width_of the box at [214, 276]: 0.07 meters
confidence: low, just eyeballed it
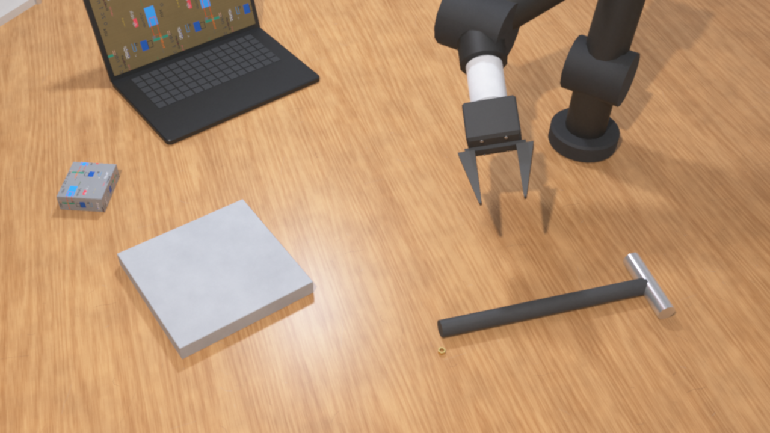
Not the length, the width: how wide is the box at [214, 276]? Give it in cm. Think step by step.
Depth ≈ 122.4 cm
Opposite edges: (148, 307), (278, 241)
Apparent span = √((278 − 148)² + (307 − 241)²) = 146 px
Focal length ≈ 840 px
Real span = depth × apparent span ÷ focal length = 122.4 × 146 ÷ 840 = 21.3 cm
